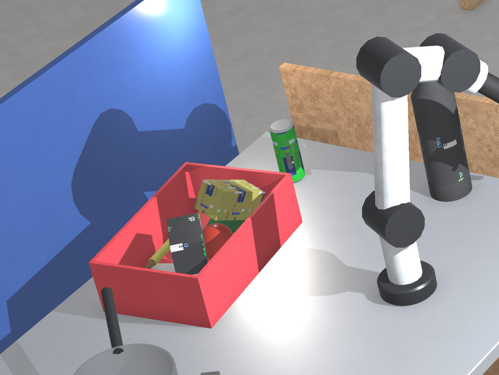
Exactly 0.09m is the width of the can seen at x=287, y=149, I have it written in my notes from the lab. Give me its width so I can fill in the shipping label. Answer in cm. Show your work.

Actual size = 9.0 cm, as given
So the width is 9.0 cm.
